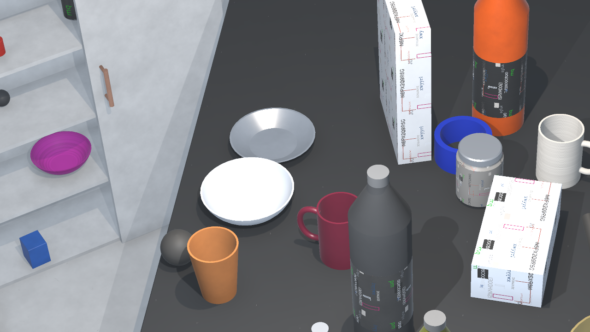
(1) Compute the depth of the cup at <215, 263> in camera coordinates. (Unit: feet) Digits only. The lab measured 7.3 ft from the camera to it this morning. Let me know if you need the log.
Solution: 7.3
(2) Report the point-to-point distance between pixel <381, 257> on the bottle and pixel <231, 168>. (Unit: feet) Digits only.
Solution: 1.6
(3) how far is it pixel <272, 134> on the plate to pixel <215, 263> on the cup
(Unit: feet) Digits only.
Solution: 1.4
